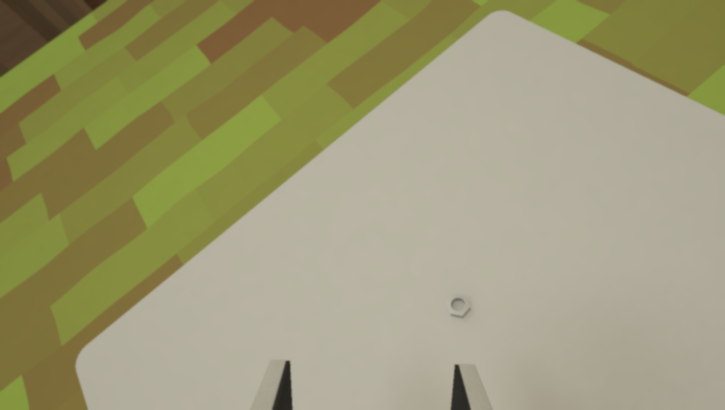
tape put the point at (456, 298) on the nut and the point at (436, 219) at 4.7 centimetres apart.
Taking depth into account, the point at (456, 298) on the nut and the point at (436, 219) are 4.7 centimetres apart.
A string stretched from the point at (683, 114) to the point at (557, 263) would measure 10.8 centimetres.
